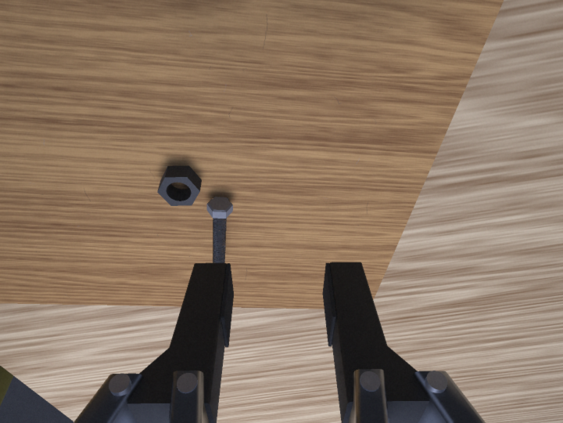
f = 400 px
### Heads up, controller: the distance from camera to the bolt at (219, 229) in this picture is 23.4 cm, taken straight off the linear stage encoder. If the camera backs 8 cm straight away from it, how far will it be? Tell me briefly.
That comes to 31.4 cm.

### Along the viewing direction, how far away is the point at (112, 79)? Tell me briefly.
18.1 cm.

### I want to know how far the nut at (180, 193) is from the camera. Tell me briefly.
Depth: 22.2 cm.

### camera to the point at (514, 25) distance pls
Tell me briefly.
17.8 cm.

